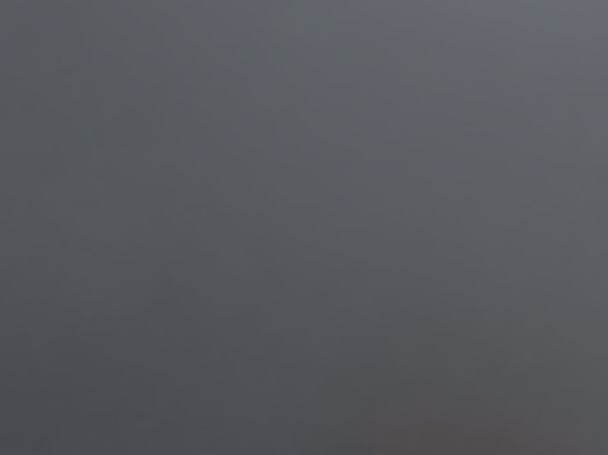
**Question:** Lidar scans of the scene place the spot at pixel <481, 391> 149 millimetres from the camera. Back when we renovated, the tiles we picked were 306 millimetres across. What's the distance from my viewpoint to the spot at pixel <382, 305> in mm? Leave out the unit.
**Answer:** 146

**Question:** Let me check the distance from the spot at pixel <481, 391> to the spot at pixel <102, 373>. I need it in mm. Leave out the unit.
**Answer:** 50

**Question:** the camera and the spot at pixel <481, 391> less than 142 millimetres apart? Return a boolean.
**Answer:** False

